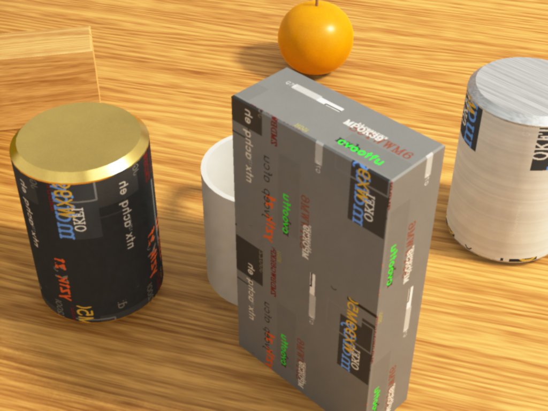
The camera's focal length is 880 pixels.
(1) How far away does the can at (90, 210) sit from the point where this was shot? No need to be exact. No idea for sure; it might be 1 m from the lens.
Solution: roughly 0.46 m
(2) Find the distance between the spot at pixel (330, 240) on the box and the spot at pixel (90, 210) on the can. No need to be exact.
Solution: roughly 0.14 m
